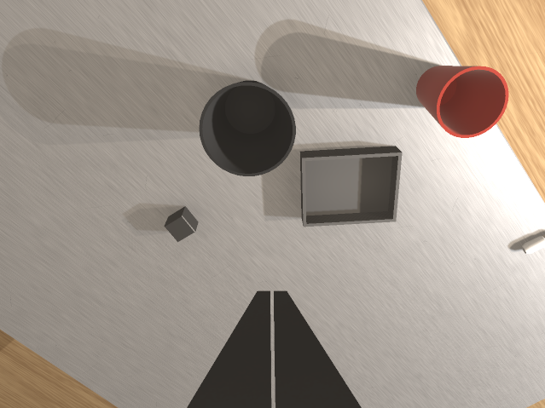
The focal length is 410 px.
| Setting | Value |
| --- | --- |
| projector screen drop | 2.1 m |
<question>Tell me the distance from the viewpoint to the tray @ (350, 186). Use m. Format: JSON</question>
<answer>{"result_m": 0.518}</answer>
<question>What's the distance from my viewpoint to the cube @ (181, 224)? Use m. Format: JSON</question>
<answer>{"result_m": 0.508}</answer>
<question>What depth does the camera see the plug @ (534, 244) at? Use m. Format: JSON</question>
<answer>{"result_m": 0.551}</answer>
